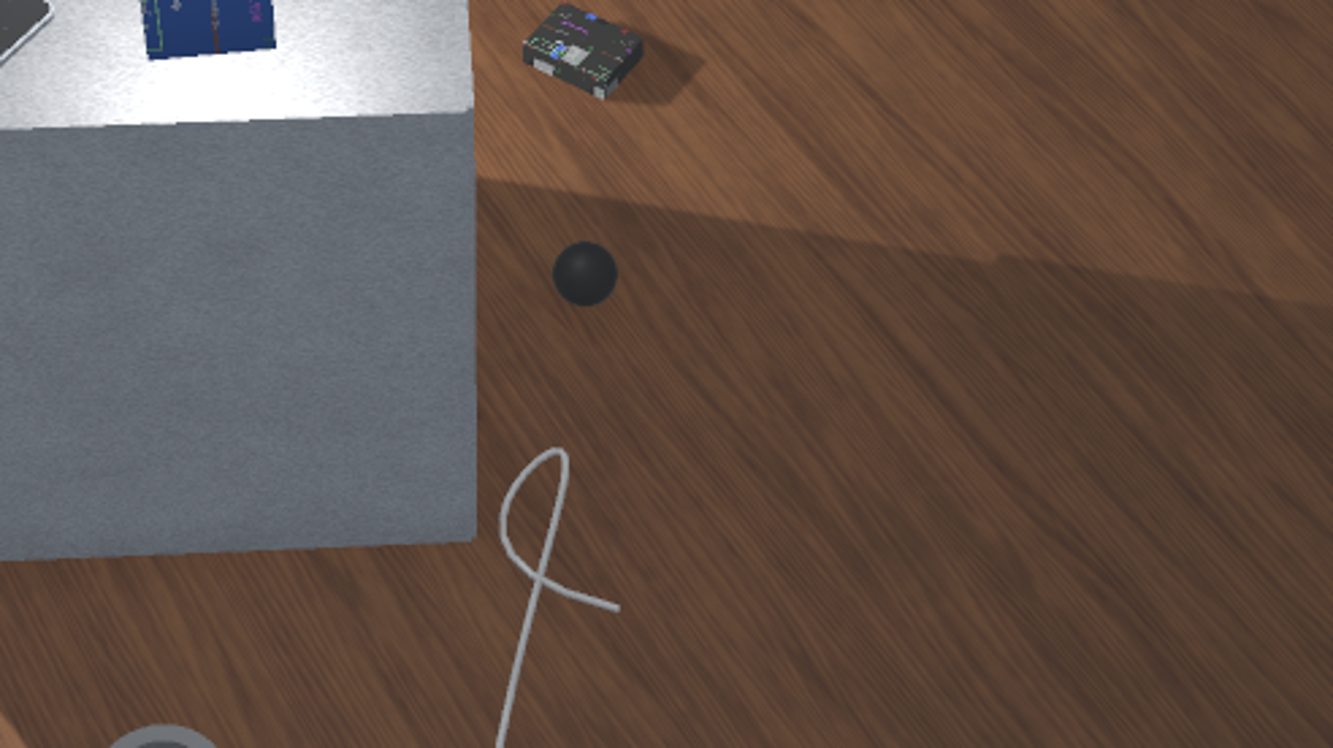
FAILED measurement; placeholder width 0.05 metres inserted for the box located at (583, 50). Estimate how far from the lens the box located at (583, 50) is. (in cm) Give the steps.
Physical size ≈ 10.1 cm
Opposite edges: (538, 30), (627, 70)
Size in the image = √((627 - 538)² + (70 - 30)²) = 98 px
Focal length ≈ 2690 px
Depth = focal length · physical size / size in the image = 2690 · 10.1 / 98 = 277.2 cm
